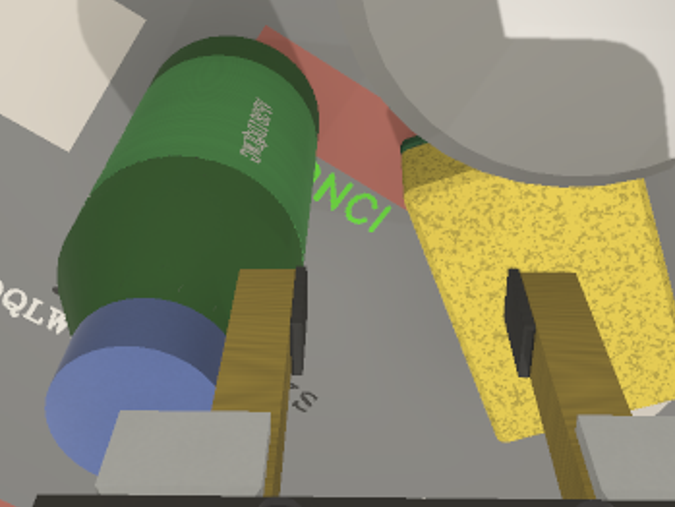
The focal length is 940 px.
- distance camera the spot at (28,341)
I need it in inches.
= 11.8
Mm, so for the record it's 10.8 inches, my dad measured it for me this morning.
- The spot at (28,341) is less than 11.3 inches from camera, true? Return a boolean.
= True
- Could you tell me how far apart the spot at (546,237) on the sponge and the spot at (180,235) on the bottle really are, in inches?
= 3.8
